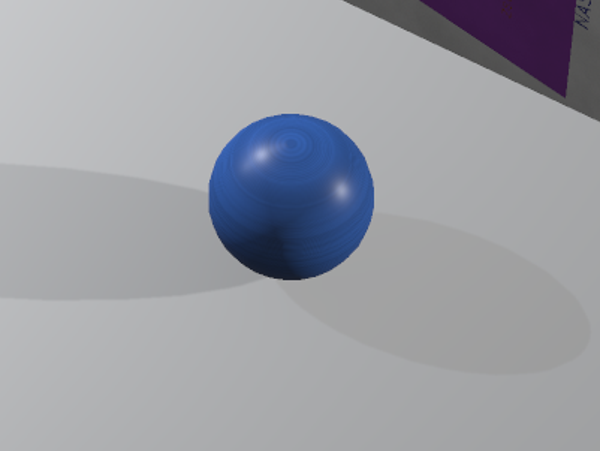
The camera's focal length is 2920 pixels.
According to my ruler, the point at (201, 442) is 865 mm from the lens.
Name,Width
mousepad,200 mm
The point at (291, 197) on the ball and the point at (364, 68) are 104 mm apart.
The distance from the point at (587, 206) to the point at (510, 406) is 81 mm.
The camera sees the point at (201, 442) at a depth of 865 mm.
